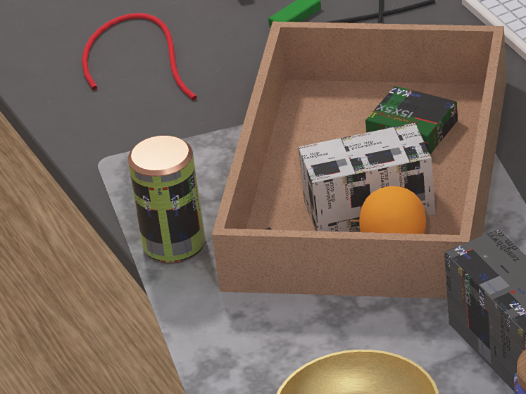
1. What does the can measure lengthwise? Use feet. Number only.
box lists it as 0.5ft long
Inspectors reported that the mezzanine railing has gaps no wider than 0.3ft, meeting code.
0.5
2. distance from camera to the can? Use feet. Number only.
9.6
